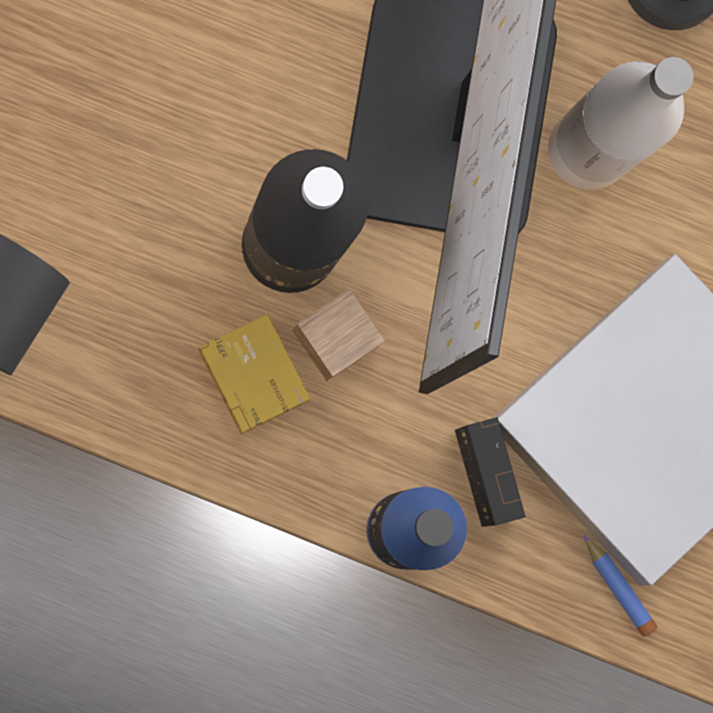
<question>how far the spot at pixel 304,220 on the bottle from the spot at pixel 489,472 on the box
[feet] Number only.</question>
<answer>1.1</answer>
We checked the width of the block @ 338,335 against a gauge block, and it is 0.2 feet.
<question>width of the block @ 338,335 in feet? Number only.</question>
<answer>0.2</answer>
